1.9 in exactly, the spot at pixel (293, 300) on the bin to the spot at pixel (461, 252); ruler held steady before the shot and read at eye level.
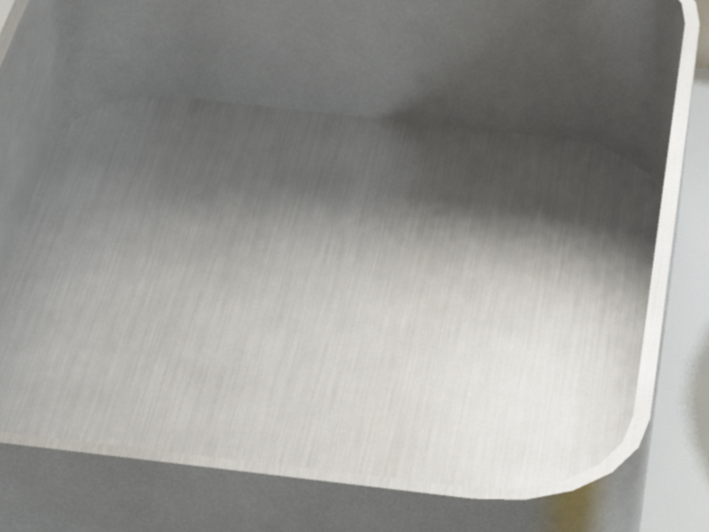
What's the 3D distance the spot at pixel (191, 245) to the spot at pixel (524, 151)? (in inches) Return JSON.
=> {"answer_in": 3.9}
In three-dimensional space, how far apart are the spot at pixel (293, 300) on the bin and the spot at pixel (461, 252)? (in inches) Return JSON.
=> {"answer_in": 1.9}
